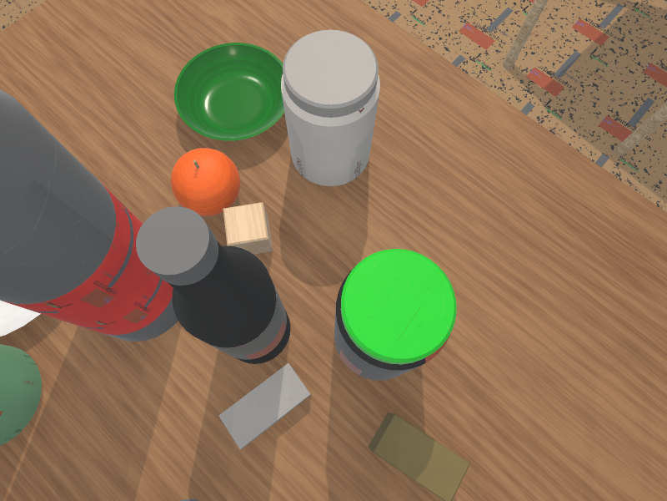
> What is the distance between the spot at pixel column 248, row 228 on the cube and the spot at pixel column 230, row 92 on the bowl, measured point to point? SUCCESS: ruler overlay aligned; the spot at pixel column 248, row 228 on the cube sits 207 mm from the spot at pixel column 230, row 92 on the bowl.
207 mm
